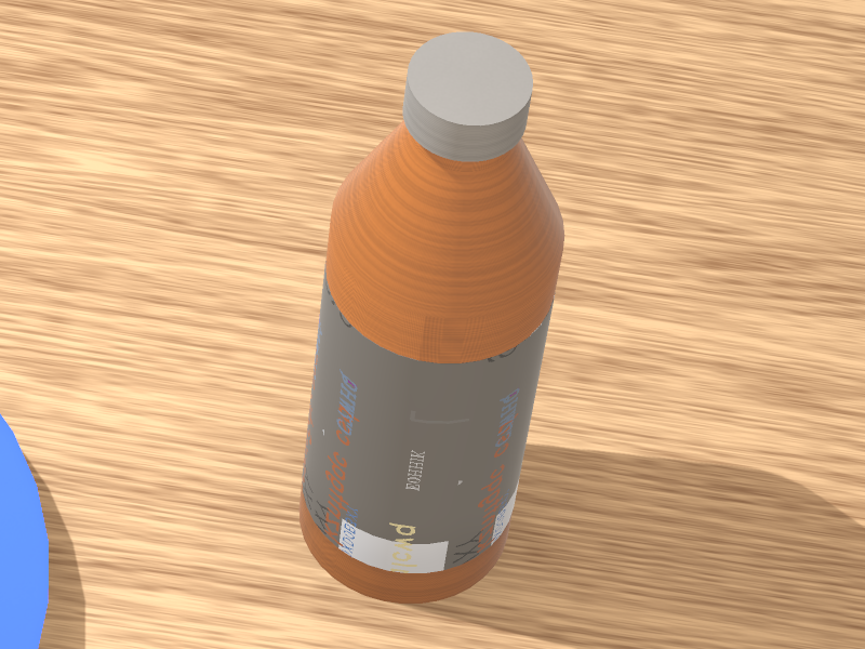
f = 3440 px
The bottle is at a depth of 84.4 cm.
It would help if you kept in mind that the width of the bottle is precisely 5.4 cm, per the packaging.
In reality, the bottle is 5.4 cm wide.
